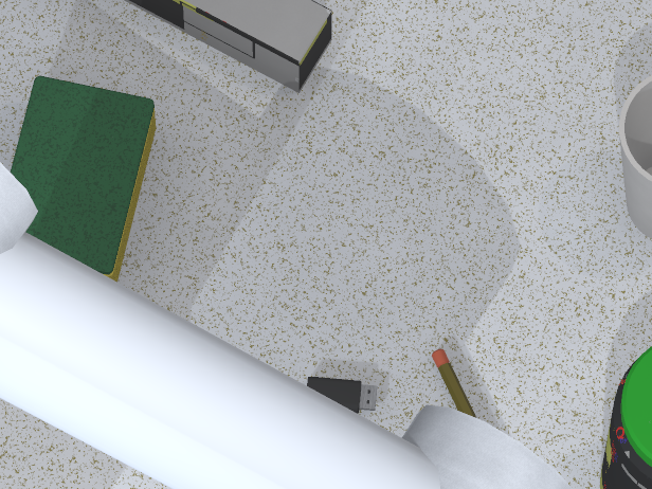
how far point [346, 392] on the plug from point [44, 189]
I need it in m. 0.2m
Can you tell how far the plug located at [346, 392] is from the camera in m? 2.75m
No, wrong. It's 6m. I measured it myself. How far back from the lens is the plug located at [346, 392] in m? 6m
